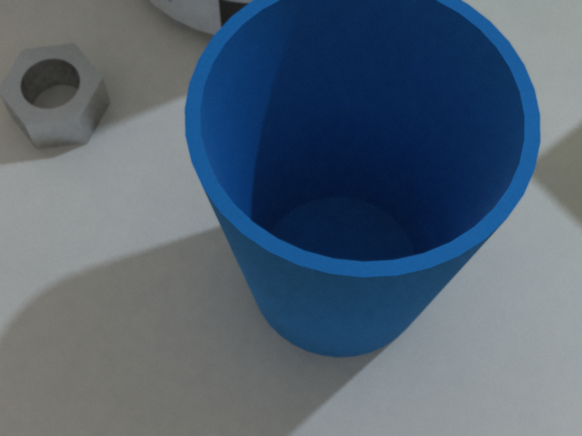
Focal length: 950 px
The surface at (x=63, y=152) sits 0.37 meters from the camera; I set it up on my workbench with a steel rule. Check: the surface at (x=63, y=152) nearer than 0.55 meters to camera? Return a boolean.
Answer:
True
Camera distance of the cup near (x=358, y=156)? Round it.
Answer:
0.33 meters.
